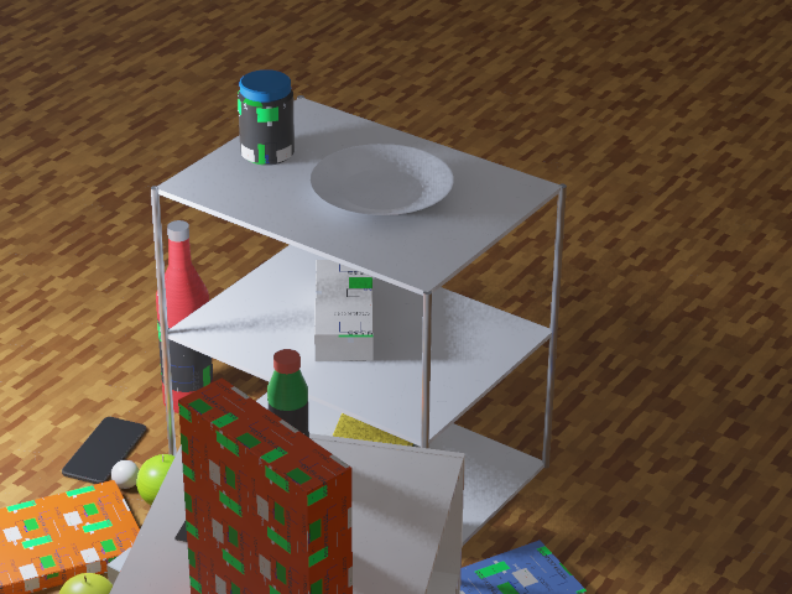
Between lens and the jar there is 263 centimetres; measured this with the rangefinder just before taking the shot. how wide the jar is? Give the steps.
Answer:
Distance = 263.0 cm, as given
Endpoints: (240, 118), (294, 116)
Size in the image = sqrt((294 - 240)**2 + (118 - 116)**2) = 54 px
Focal length ~ 2010 px
Real size = distance * size in the image / focal length = 263.0 * 54 / 2010 = 7.1 cm
